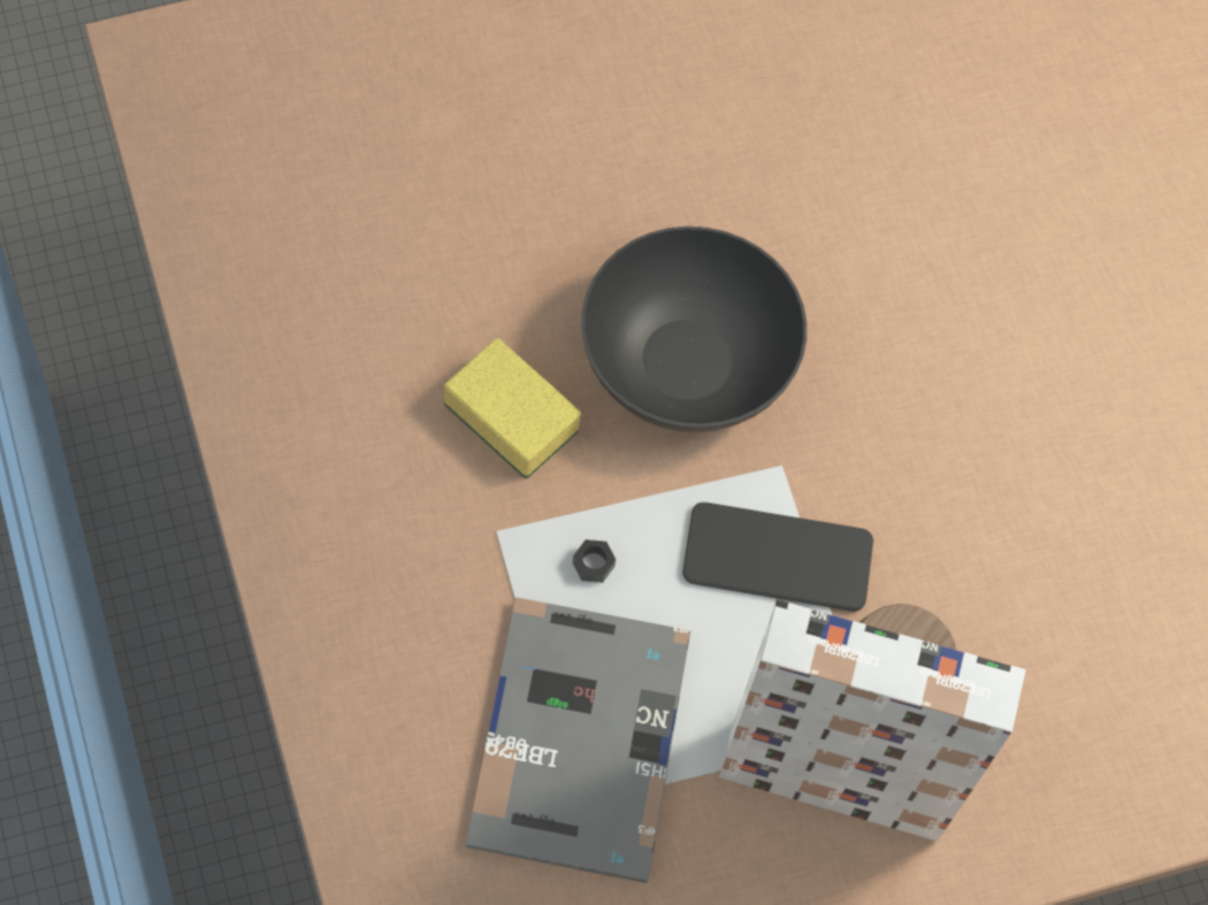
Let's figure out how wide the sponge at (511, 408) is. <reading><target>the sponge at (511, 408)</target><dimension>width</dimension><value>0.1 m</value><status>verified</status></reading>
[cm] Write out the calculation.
Actual size = 10.0 cm (given)
There's nothing to calculate: the width is 10.0 cm.
